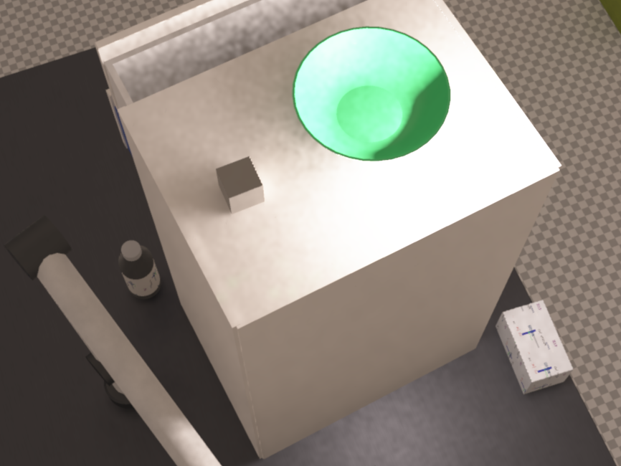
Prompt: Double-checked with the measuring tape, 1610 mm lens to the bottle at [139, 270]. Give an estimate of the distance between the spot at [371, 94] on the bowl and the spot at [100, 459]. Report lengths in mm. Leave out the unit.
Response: 789

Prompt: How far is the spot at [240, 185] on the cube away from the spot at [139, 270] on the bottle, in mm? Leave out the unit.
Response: 595

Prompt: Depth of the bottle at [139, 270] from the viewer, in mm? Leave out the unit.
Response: 1610

